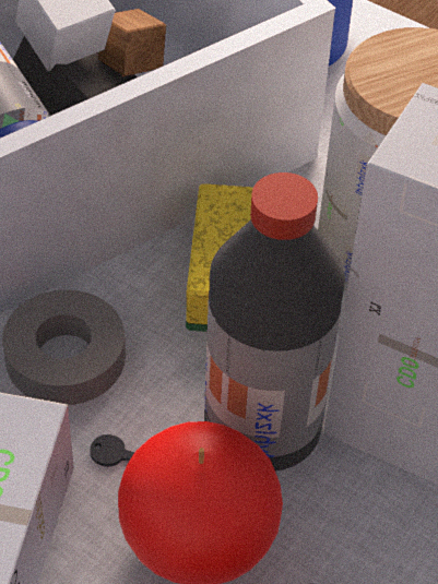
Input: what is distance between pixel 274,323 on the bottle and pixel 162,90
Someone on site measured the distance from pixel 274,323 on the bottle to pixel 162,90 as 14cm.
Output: 14cm
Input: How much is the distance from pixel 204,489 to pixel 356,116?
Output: 17.1cm
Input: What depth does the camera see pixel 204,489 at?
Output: 48.3cm
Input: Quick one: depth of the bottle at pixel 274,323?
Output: 48.3cm
